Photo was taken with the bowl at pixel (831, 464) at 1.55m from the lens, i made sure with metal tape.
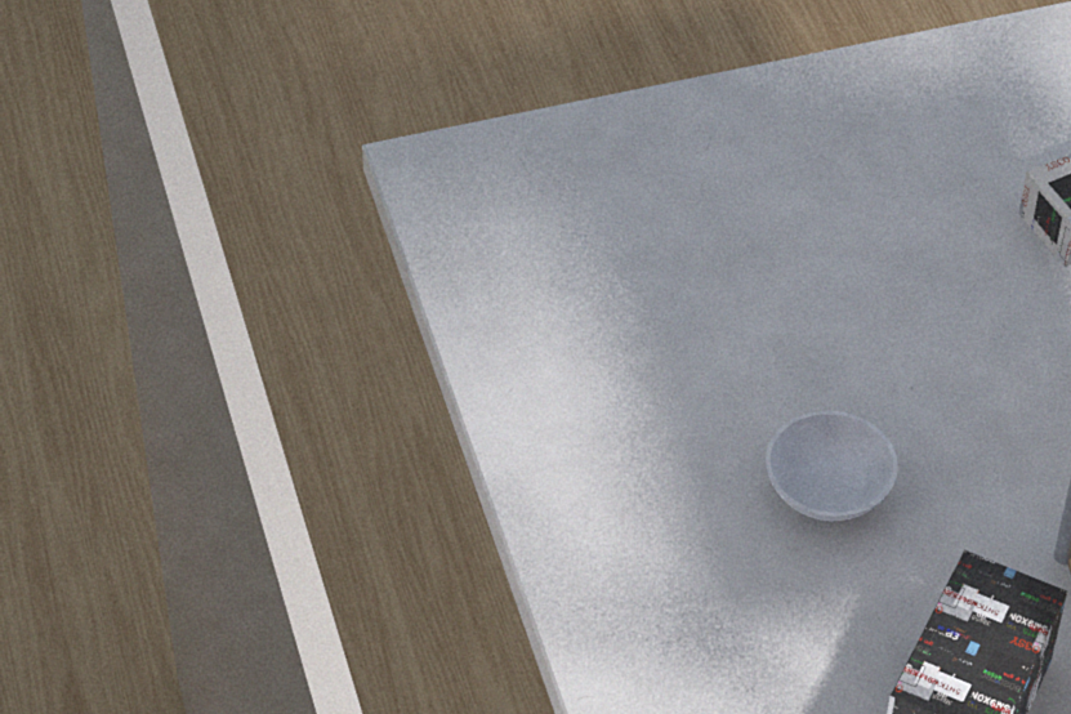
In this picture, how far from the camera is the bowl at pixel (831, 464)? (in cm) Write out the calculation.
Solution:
Distance: about 155.0 cm (given)
No estimate is needed, so the answer is 155.0 cm.
